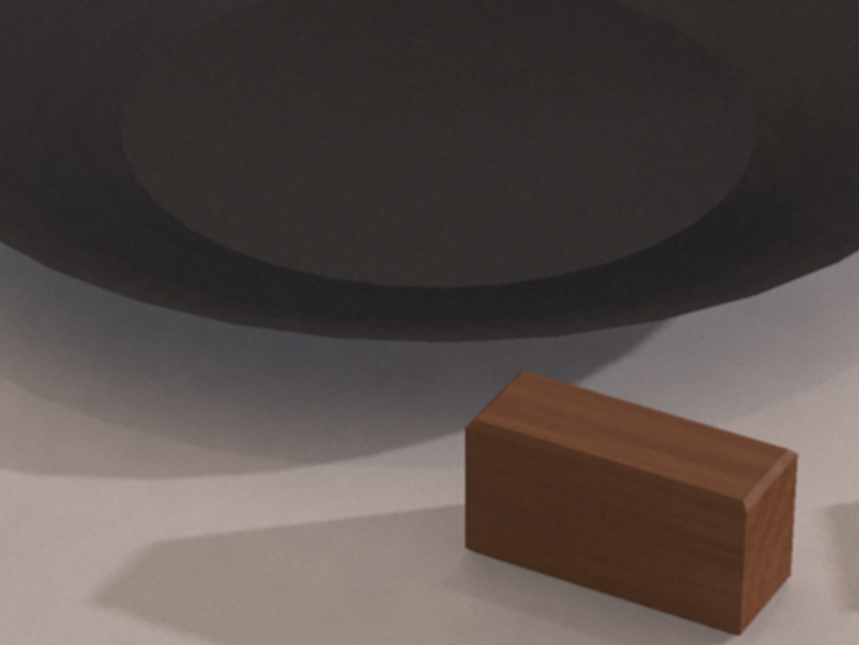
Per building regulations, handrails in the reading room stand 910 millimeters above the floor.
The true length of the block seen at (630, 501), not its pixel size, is 55 millimeters.
